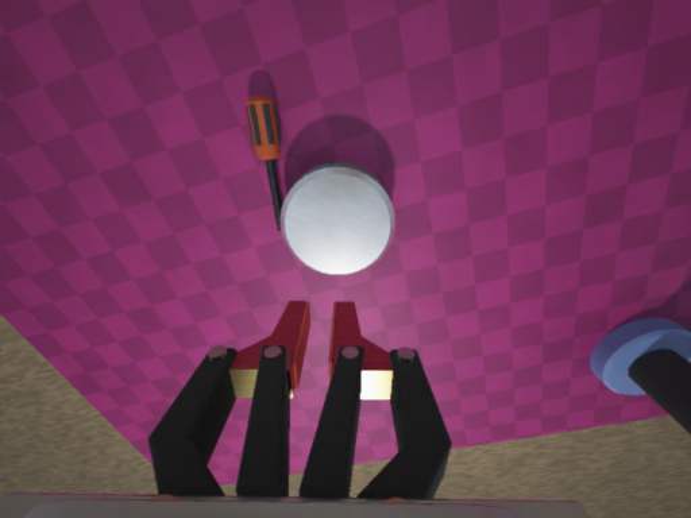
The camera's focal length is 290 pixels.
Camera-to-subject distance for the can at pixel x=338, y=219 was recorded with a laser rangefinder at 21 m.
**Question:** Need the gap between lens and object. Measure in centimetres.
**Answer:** 21 m can't be right. It looks like about 20.6 cm.

